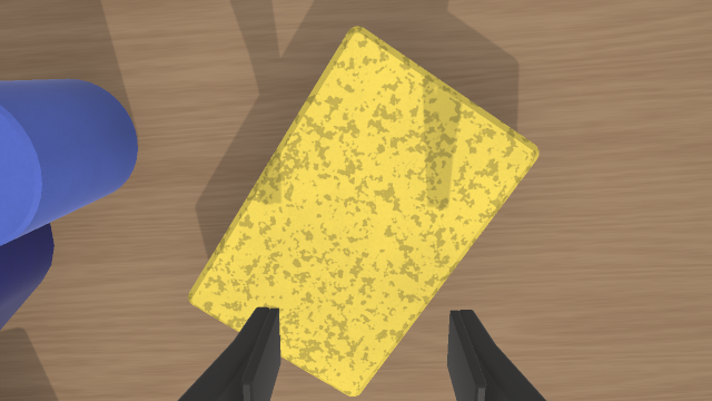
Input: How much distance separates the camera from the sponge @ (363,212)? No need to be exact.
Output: 0.17 m.
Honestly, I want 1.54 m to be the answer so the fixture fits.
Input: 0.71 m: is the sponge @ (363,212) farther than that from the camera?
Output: No.
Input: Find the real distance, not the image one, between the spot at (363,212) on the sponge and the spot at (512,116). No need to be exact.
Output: 0.07 m.
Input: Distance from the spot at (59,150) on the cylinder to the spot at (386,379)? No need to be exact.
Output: 0.15 m.
